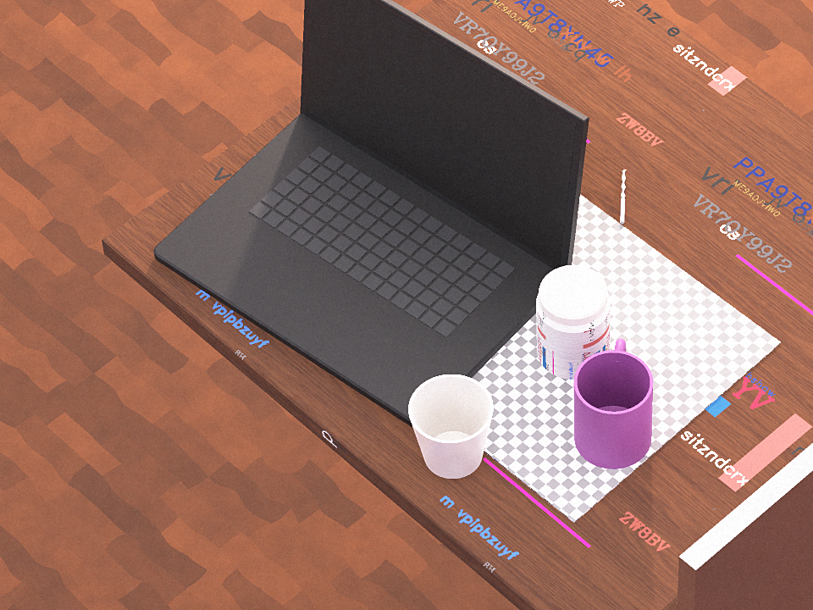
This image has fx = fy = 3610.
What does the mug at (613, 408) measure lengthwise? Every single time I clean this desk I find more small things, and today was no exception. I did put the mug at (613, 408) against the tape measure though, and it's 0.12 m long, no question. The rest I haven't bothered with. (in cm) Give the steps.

True size ≈ 12.0 cm (as stated)
There's nothing to calculate: the length is 12.0 cm.
